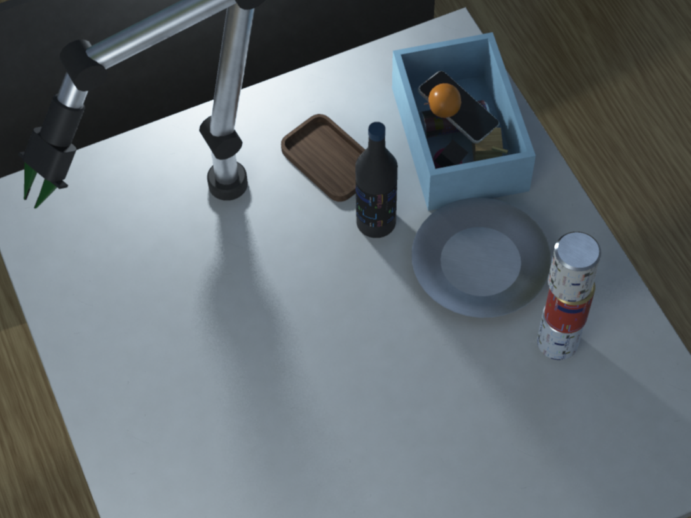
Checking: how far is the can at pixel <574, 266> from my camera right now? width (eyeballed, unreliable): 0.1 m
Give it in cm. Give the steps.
Real size ≈ 7.2 cm
Edge pixels: (552, 261), (596, 272)
Size in pixels = √((596 − 552)² + (272 − 261)²) = 45 px
Focal length ≈ 1430 px
Distance from the camera = focal length × real size ÷ size in pixels = 1430 × 7.2 ÷ 45 = 228.8 cm
